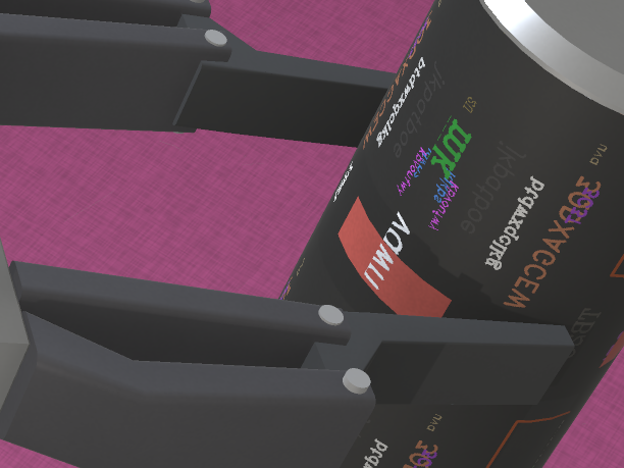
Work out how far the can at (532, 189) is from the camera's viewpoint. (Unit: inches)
Around 15 inches.
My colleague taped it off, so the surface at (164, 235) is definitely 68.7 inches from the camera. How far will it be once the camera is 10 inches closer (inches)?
It works out to 58.7 inches.
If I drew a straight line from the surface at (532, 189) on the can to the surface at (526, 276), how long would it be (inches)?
It comes to 0.8 inches.
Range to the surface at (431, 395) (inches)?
Depth: 15.4 inches.
